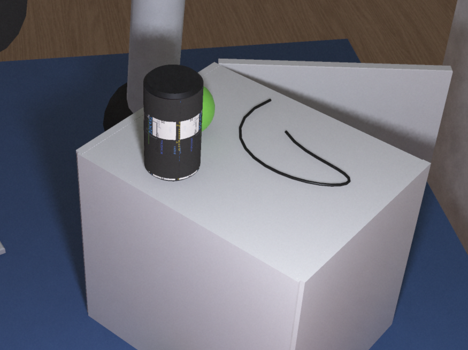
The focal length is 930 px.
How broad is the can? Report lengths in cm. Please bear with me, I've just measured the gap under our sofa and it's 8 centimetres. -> roughly 6.4 centimetres
